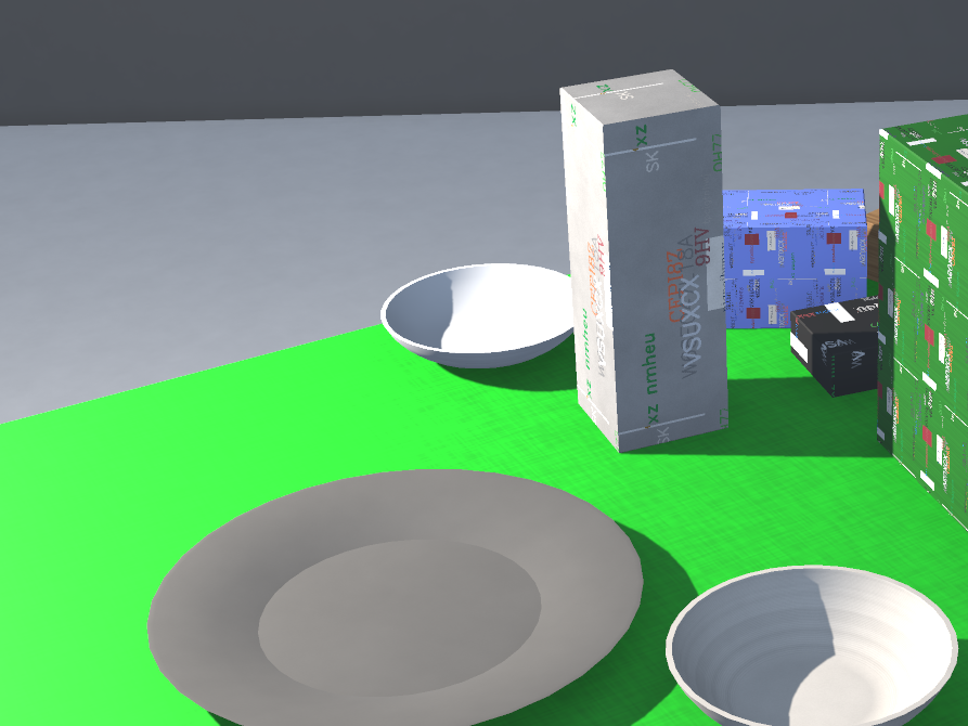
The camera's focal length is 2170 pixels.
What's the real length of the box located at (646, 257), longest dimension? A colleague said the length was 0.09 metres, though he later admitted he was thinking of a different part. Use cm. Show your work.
Distance ≈ 125.8 cm
Endpoints: (638, 74), (660, 442)
Apparent span = √((660 − 638)² + (442 − 74)²) = 369 px
Real span = distance × apparent span ÷ focal length = 125.8 × 369 ÷ 2170 = 21.4 cm
